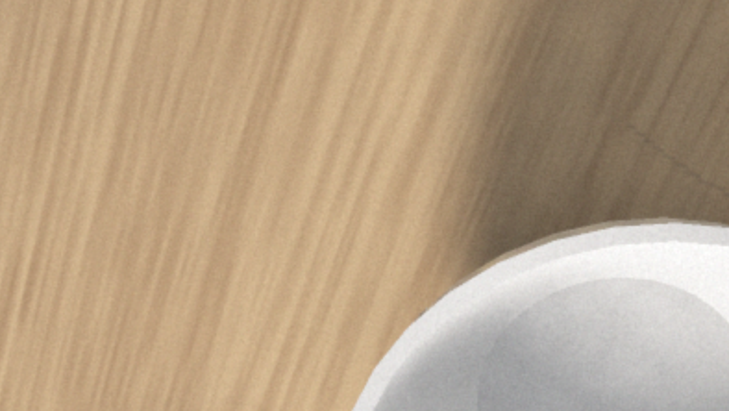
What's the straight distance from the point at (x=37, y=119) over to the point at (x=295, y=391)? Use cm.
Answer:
Straight-line distance, the point at (x=37, y=119) to the point at (x=295, y=391): 7.1 cm.
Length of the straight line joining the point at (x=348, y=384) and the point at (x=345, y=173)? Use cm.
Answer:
Straight-line distance, the point at (x=348, y=384) to the point at (x=345, y=173): 4.5 cm.
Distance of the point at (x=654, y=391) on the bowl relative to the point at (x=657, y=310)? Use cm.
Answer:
The Euclidean distance from the point at (x=654, y=391) on the bowl to the point at (x=657, y=310) measures 1.8 cm.
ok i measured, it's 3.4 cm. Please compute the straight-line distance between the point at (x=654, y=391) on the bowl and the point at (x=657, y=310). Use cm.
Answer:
Taking depth into account, the point at (x=654, y=391) on the bowl and the point at (x=657, y=310) are 3.4 cm apart.
